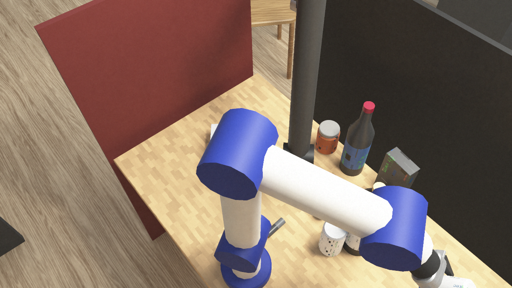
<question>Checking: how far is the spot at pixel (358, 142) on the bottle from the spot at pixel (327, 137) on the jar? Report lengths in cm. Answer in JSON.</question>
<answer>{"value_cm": 13.7}</answer>
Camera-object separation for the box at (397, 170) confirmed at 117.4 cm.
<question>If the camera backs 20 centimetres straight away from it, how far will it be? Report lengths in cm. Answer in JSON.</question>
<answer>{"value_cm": 137.4}</answer>
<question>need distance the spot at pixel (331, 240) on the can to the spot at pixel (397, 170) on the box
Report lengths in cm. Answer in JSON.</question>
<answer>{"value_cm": 27.8}</answer>
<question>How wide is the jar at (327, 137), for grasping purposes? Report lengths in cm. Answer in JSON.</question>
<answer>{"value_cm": 6.9}</answer>
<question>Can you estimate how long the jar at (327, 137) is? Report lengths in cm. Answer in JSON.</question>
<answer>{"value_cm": 11.5}</answer>
